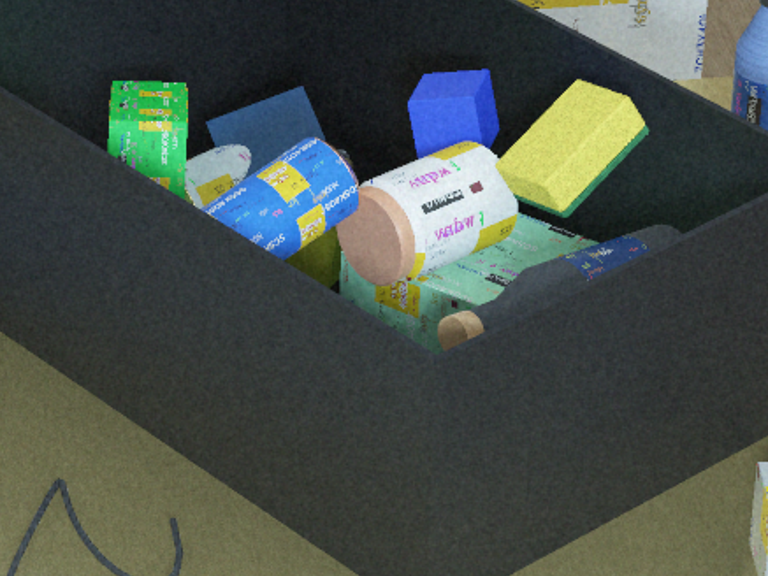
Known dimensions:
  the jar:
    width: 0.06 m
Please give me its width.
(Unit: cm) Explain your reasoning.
Real span = 6.0 cm, as given
So the width is 6.0 cm.
